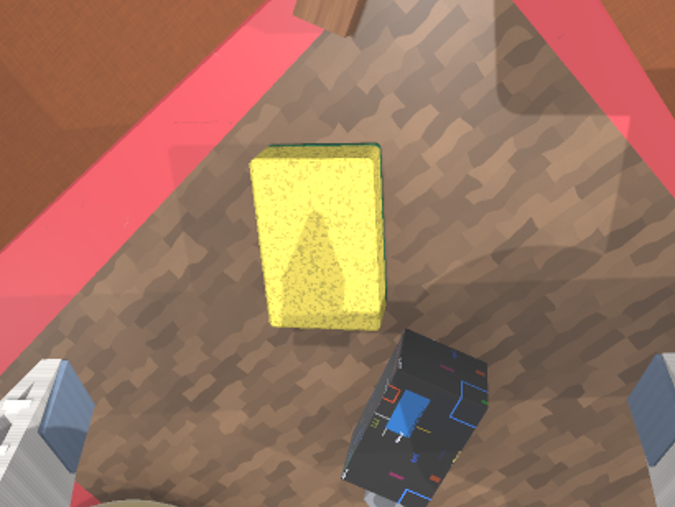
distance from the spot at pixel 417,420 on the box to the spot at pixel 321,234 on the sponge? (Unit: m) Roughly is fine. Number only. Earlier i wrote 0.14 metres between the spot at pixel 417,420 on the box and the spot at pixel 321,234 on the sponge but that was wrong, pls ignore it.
0.12
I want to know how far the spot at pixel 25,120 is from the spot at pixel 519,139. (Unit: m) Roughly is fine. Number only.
1.03
